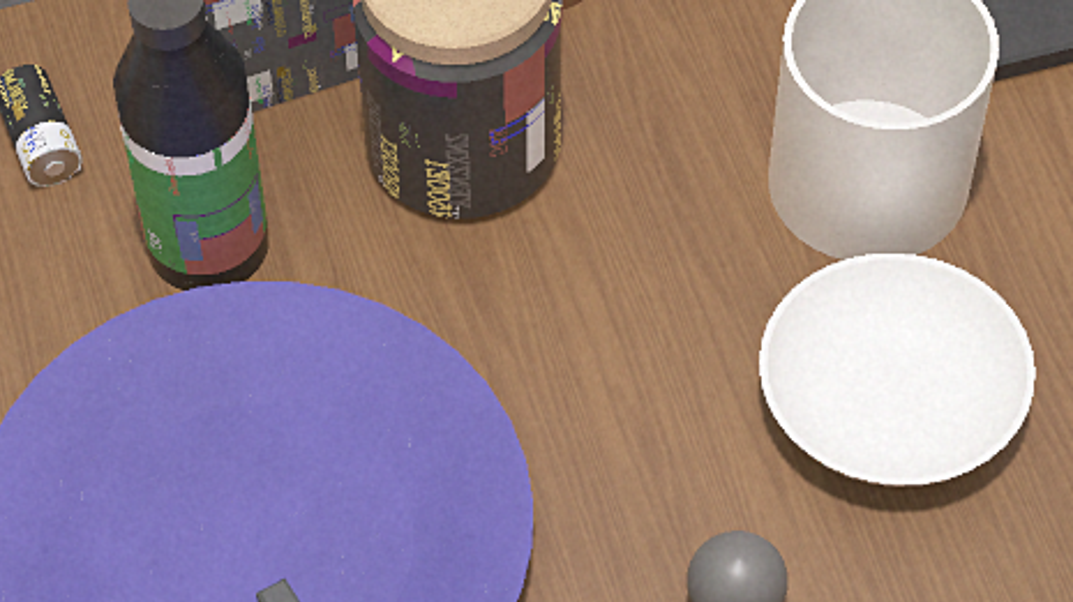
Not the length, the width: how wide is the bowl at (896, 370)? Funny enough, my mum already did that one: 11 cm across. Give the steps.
True span ≈ 11.0 cm (given)
Answer: 11.0 cm
